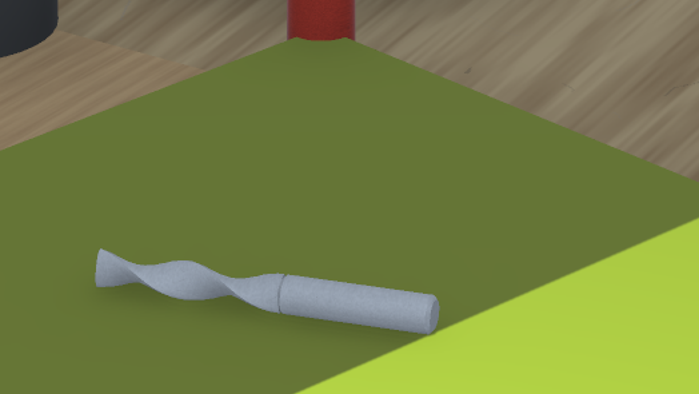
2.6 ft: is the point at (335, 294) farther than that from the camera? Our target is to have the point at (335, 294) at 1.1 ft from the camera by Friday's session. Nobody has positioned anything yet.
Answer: Yes
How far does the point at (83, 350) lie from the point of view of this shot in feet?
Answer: 5 ft
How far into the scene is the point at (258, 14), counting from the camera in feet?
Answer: 5.7 ft
